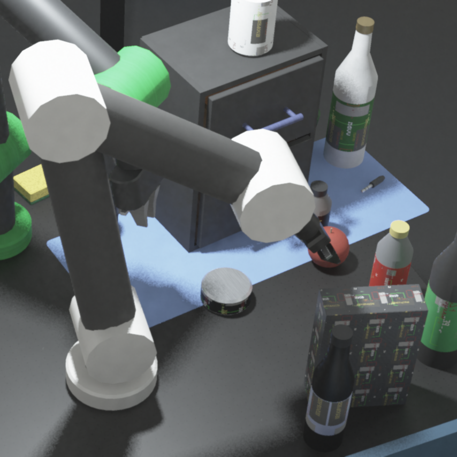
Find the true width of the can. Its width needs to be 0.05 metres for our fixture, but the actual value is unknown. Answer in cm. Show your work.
Distance from the camera ≈ 222.7 cm
Endpoints: (200, 291), (251, 291)
Apparent span = 251 - 200 = 51 px
Focal length ≈ 1350 px
Real span = distance from the camera * apparent span / focal length = 222.7 * 51 / 1350 = 8.4 cm
